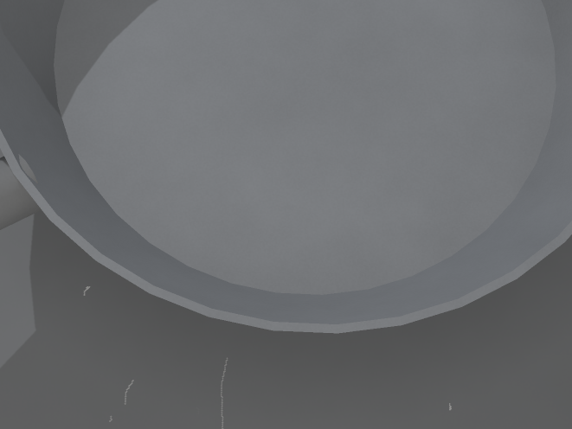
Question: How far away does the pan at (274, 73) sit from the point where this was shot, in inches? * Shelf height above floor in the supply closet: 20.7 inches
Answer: 25 inches

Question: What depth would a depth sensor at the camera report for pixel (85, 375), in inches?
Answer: 23.3 inches

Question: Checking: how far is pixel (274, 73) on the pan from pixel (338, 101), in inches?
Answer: 1 inch

